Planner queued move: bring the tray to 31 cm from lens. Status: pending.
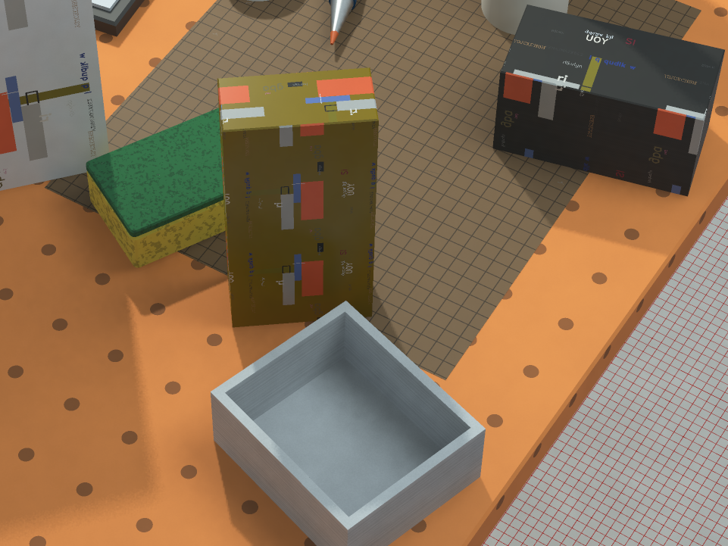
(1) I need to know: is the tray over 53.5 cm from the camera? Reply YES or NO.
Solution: YES.
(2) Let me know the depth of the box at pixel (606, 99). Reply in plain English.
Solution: The box at pixel (606, 99) is at a depth of 124.3 cm.
